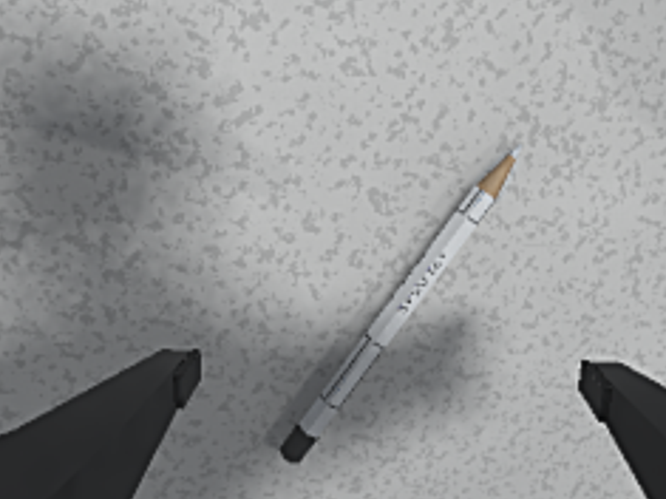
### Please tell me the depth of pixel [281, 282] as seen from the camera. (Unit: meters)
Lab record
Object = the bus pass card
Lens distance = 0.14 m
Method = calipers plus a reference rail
approximately 0.186 m

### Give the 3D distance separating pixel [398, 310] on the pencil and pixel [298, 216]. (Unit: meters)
approximately 0.041 m

